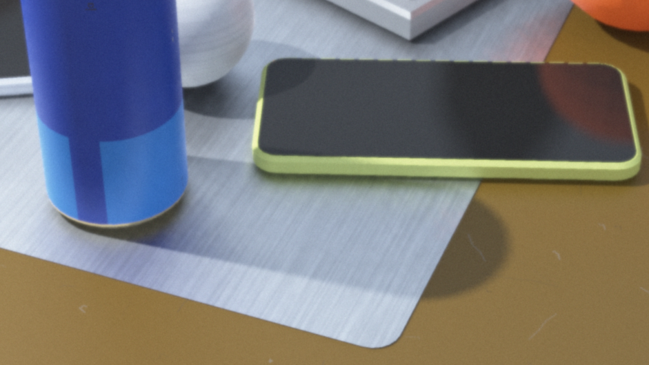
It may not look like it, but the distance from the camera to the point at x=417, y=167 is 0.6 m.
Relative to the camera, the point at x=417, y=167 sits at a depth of 0.6 m.
